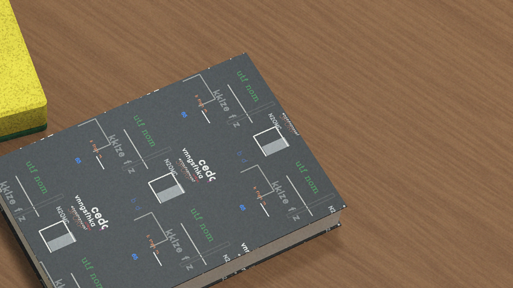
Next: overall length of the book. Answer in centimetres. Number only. 17.8
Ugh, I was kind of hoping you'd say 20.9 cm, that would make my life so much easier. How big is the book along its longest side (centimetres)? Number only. 17.8
